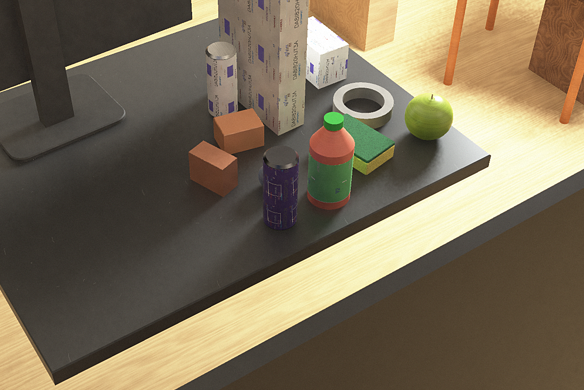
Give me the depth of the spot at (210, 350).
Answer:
approximately 1.98 meters
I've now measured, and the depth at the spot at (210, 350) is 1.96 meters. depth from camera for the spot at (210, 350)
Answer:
1.96 meters
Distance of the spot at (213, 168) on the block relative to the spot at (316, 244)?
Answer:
approximately 0.2 meters
